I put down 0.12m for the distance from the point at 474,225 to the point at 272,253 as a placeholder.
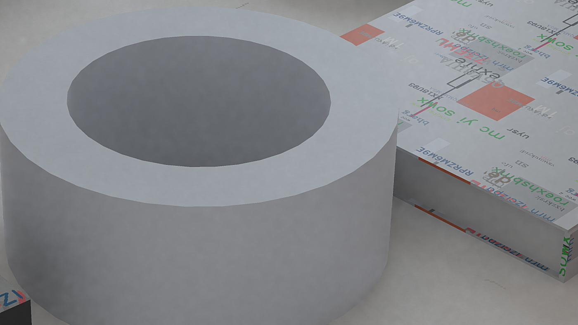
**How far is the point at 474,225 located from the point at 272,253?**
roughly 0.09m

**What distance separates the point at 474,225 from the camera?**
roughly 0.566m

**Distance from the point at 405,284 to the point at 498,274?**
roughly 0.028m

